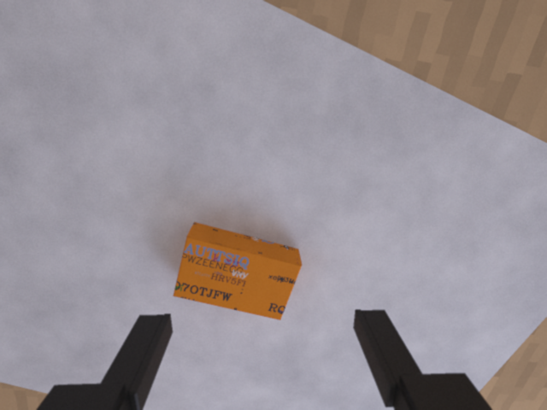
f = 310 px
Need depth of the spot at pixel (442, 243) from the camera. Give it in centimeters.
Close to 21.1 cm.

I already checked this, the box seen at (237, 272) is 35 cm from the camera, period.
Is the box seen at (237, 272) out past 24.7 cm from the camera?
Yes

